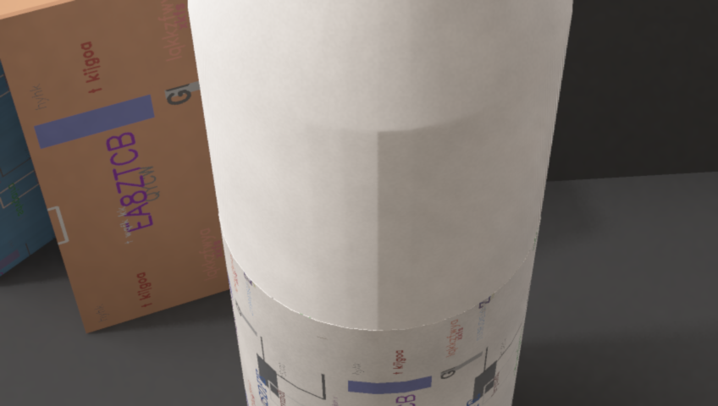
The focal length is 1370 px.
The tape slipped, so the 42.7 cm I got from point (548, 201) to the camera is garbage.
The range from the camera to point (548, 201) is 56.9 cm.
